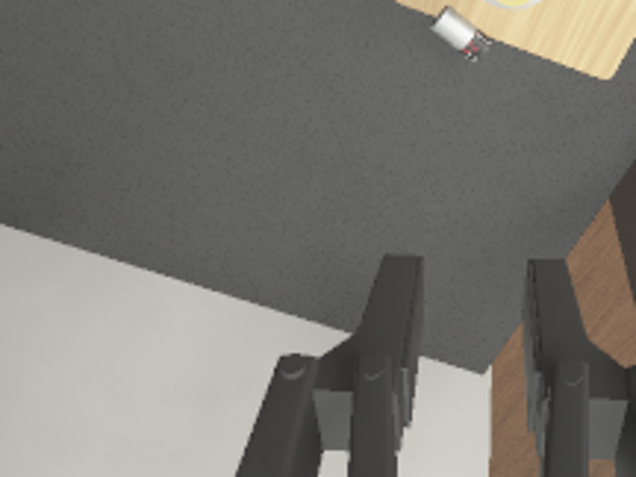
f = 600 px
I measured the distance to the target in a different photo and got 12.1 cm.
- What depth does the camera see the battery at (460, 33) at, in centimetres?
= 47.1
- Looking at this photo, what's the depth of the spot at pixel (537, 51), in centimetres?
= 48.7
